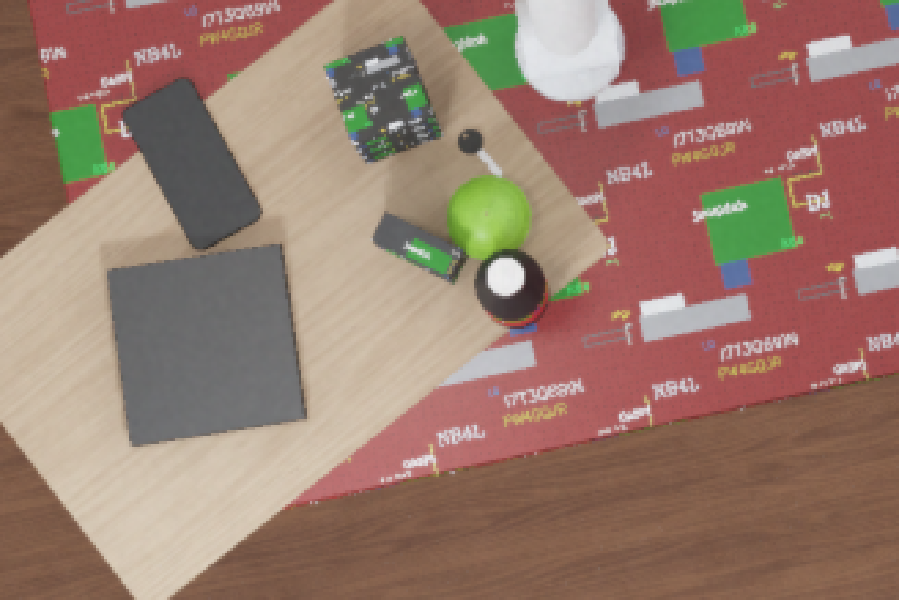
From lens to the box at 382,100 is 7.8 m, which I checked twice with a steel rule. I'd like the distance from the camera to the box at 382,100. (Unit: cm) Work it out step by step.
Distance from the camera = 780.0 cm (as stated)
There's nothing to calculate: the depth is 780.0 cm.
